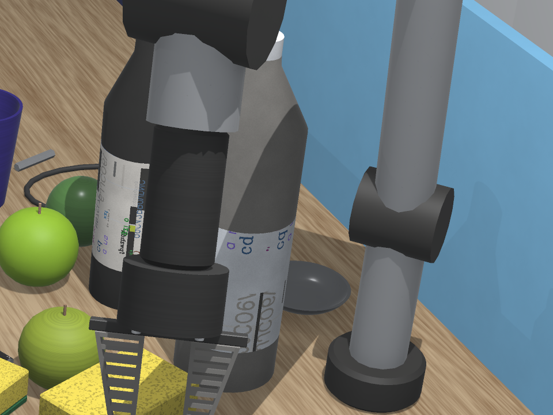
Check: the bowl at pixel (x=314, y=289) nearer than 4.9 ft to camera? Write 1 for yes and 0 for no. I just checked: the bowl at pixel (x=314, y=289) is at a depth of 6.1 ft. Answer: 0.
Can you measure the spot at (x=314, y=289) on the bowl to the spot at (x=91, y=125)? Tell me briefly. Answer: Straight line: 1.3 ft.
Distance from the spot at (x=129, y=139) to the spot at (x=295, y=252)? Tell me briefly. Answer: Straight line: 1 ft.
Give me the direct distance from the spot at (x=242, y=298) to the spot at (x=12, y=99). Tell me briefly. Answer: It comes to 1.4 ft.
